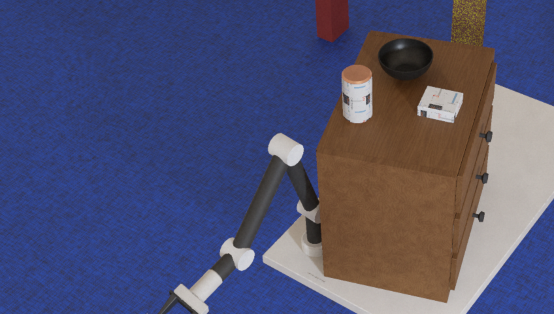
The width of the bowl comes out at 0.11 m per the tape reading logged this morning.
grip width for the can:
0.06 m
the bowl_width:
0.11 m
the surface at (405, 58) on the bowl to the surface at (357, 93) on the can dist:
0.23 m
